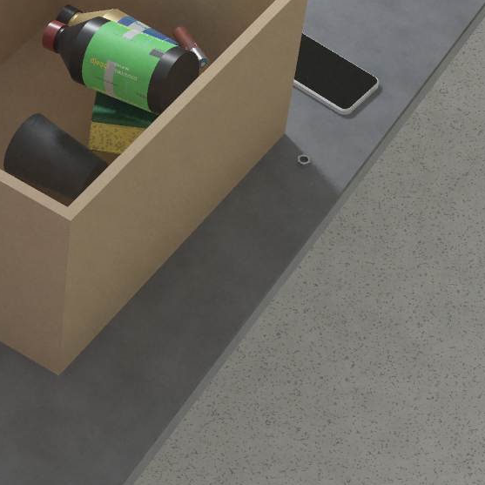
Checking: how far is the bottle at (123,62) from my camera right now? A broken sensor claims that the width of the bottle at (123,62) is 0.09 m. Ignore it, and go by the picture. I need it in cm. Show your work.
Actual size ≈ 6.8 cm
Edges: (105, 93), (131, 28)
Size in the image = √((131 - 105)² + (93 - 28)²) = 70 px
Focal length ≈ 2210 px
Depth = focal length × actual size / size in the image = 2210 × 6.8 / 70 = 214.7 cm
